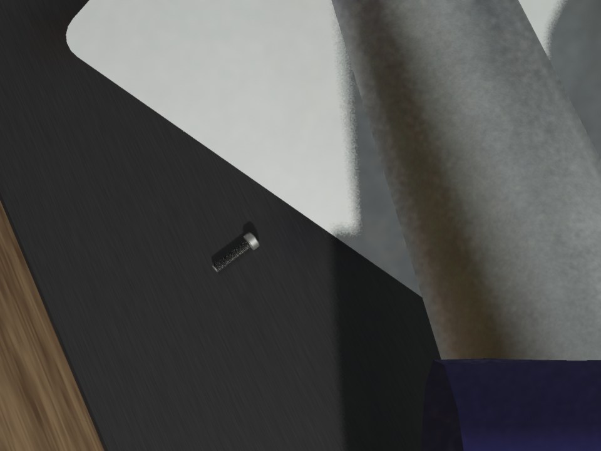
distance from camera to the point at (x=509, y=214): 25.4 centimetres
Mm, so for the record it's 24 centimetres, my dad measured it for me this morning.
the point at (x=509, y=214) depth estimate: 24 centimetres
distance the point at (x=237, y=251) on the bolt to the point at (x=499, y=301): 31.3 centimetres
